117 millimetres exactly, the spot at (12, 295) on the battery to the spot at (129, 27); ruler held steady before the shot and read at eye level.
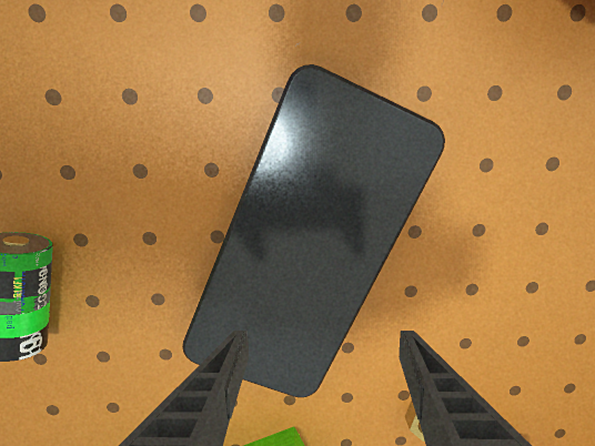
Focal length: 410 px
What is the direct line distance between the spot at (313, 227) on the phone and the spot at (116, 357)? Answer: Straight line: 120 millimetres.
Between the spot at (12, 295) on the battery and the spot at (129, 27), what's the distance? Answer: Using the given value, 117 millimetres.
